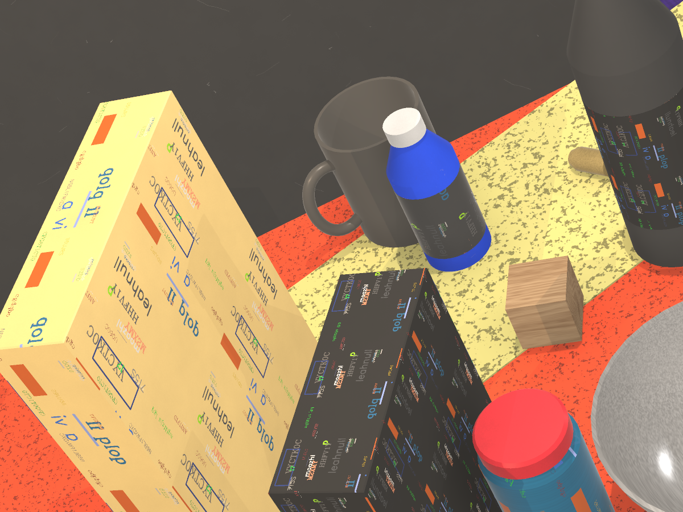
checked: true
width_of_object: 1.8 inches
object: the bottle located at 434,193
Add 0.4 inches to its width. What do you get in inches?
That would be 2.2 inches.

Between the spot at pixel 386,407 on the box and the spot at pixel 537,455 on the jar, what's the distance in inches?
Straight line: 3.4 inches.

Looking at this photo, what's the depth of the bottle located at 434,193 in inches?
It's 37.4 inches away.

